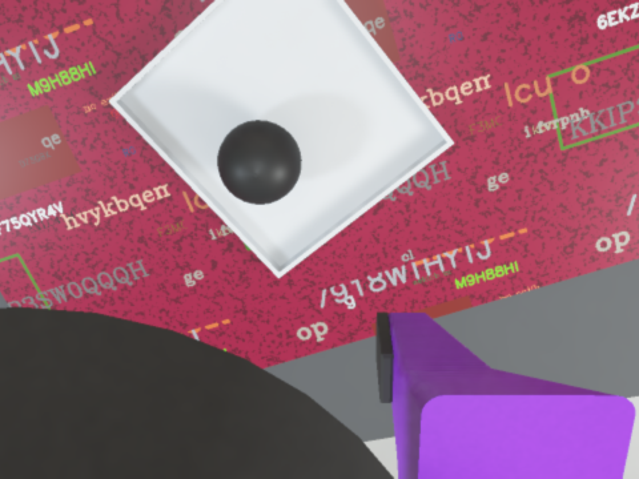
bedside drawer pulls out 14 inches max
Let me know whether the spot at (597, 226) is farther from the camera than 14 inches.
yes
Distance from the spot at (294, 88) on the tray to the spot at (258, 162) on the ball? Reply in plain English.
Around 3 inches.
